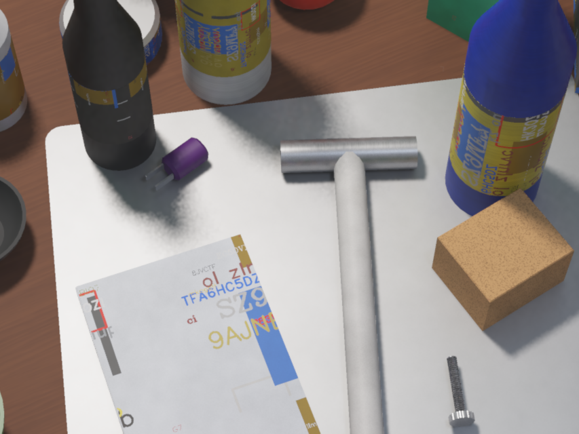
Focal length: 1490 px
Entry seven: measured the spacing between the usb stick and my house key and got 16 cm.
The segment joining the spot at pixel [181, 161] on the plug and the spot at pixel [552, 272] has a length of 31 cm.
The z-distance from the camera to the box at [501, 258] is 112 cm.
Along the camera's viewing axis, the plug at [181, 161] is 120 cm out.
